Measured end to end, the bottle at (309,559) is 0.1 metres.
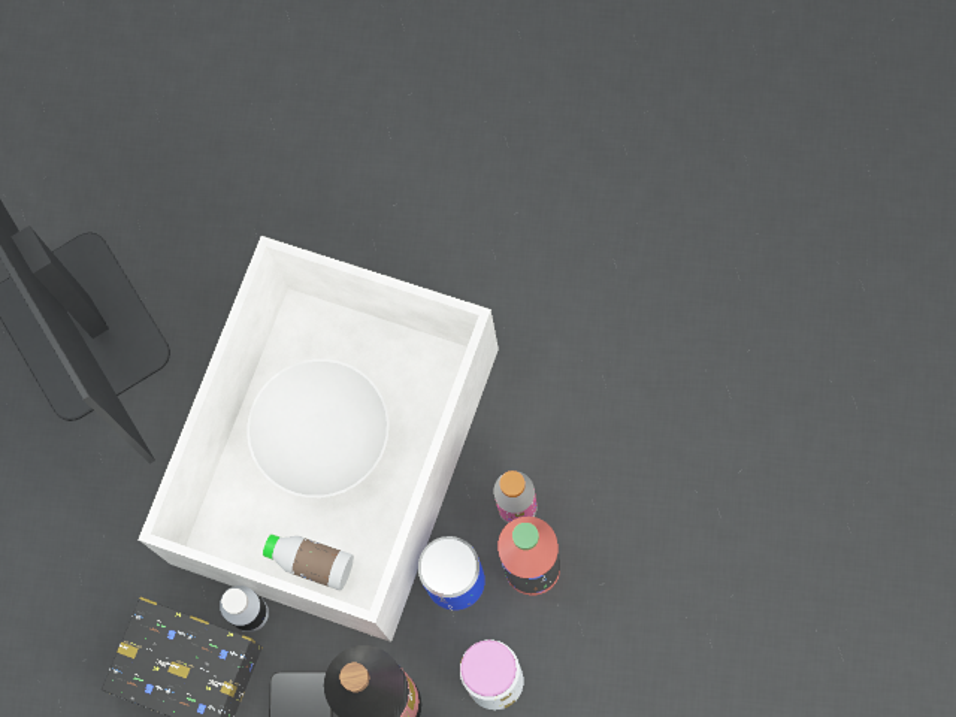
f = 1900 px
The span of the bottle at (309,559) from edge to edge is 0.04 metres.
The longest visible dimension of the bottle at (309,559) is 0.1 metres.
